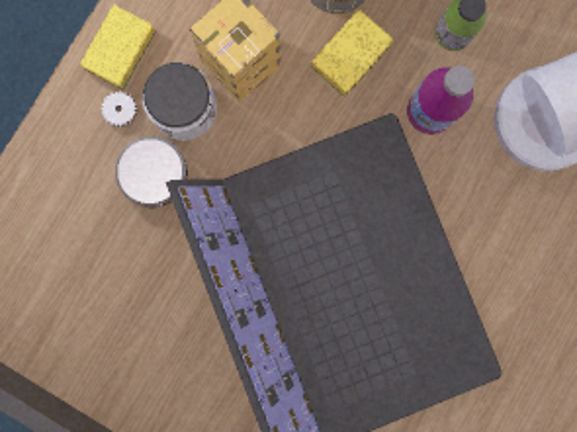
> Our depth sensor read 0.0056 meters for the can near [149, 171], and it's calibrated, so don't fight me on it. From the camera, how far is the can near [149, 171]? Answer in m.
I think there's been a mix-up: it looks like 1.35 meters, not 0.0056 meters.
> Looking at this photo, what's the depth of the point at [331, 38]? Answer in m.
It's about 1.39 meters away.
